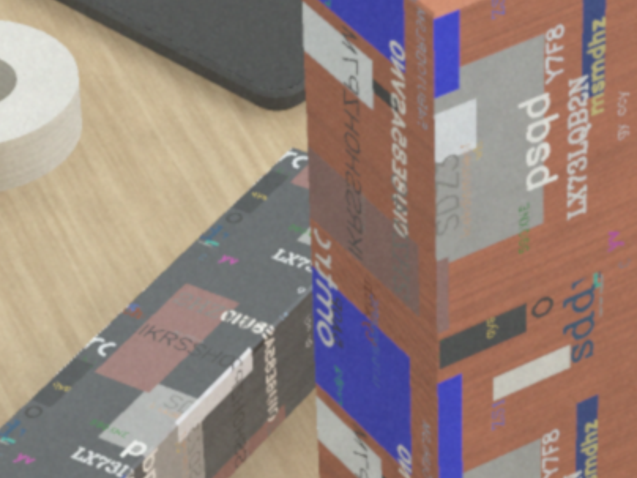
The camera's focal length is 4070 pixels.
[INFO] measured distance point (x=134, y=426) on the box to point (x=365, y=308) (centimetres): 19
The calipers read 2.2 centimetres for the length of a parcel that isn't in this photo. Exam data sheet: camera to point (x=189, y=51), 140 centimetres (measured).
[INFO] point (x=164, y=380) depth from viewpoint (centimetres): 120.9
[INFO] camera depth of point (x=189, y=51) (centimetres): 140
